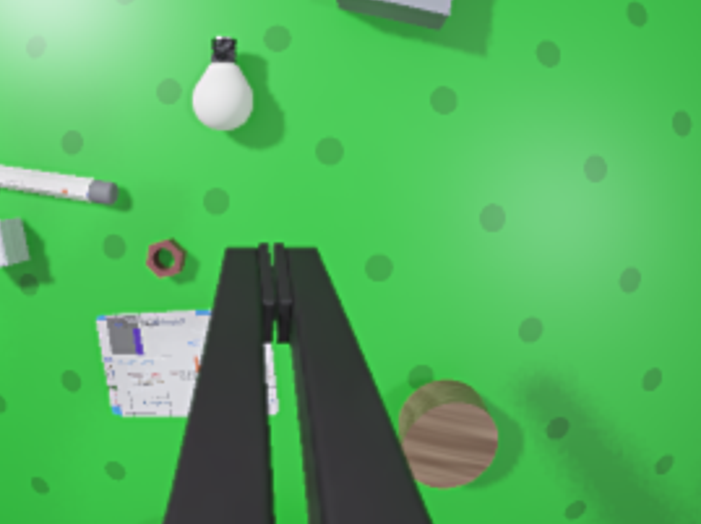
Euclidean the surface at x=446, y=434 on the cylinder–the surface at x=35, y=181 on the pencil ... 8.7 inches.
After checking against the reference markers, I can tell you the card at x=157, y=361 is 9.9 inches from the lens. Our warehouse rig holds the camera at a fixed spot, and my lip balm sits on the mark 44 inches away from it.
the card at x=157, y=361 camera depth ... 9.9 inches.
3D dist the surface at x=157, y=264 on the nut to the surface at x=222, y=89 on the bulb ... 3.4 inches.
